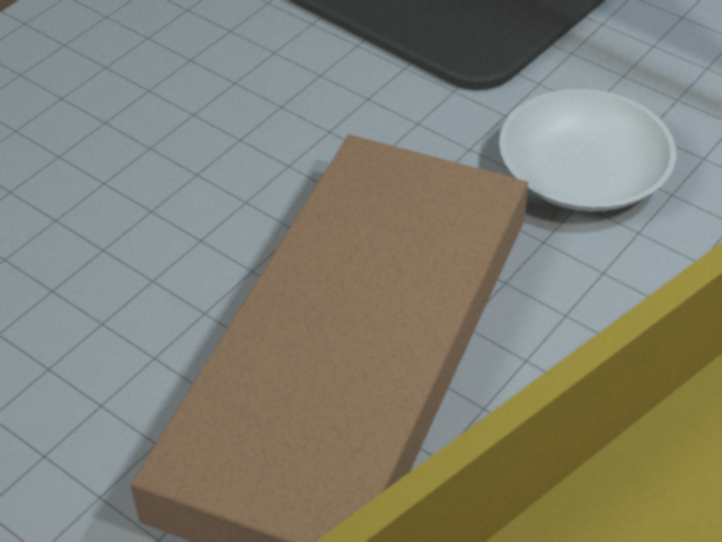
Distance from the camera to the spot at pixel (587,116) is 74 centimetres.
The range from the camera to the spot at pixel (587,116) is 74 centimetres.
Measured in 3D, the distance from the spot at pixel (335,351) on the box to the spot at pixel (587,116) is 23.5 centimetres.
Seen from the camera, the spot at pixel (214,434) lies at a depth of 56.8 centimetres.
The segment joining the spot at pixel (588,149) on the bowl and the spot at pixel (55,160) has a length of 29.9 centimetres.
